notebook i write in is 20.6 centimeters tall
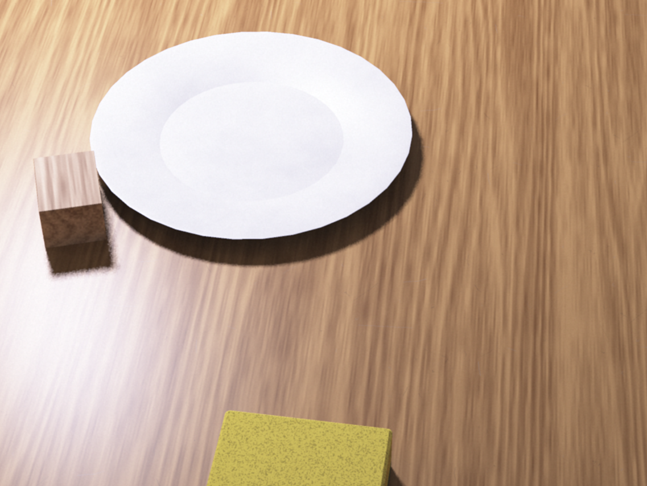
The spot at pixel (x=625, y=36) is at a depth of 133 centimeters.
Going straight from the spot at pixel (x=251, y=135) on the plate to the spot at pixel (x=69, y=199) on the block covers 17.1 centimeters.
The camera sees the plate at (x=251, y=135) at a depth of 123.2 centimeters.
